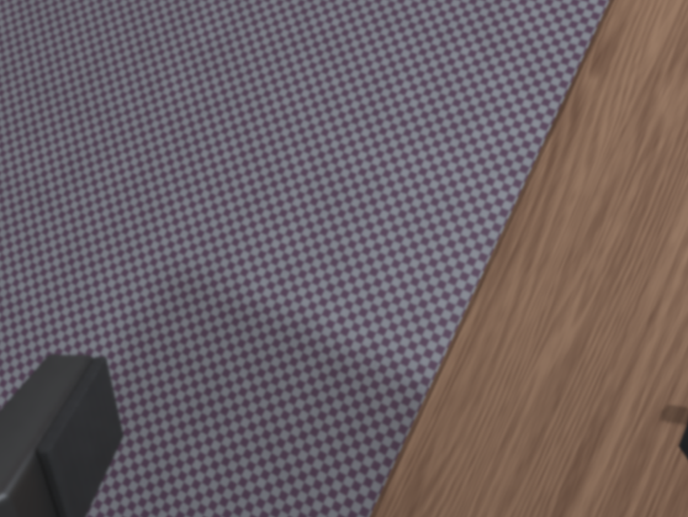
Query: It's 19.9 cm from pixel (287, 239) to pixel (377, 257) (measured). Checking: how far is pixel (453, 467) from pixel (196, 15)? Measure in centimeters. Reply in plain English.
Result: 138.4 cm
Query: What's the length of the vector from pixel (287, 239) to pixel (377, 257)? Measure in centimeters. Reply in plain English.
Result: It comes to 19.9 cm.
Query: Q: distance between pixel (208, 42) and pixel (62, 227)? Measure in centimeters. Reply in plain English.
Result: I get 55.9 cm.
